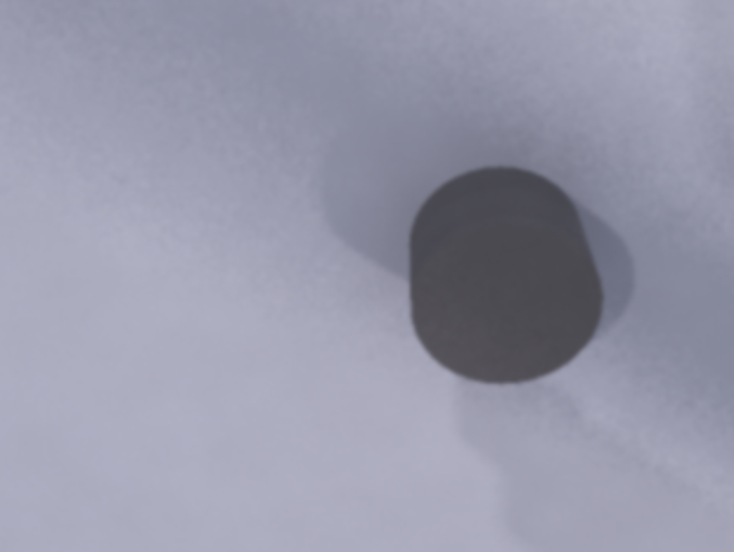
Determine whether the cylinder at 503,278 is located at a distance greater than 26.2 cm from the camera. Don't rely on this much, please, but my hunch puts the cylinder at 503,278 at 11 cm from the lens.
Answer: nope
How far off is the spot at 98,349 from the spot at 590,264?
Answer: about 9.9 cm
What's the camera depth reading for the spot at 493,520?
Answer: about 22.5 cm
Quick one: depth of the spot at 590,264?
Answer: about 16.5 cm
